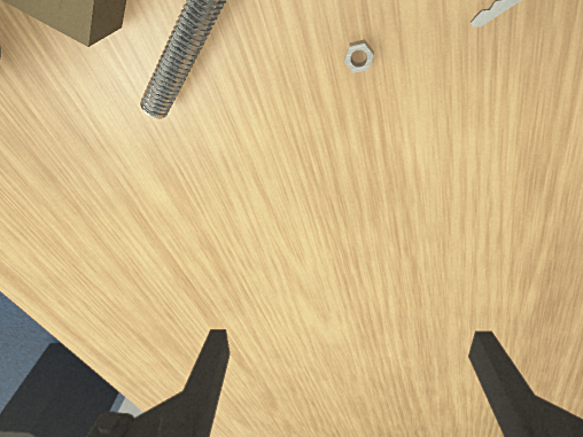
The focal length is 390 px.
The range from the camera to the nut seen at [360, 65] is 200mm.
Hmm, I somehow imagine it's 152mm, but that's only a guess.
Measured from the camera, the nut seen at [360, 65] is 200mm away.
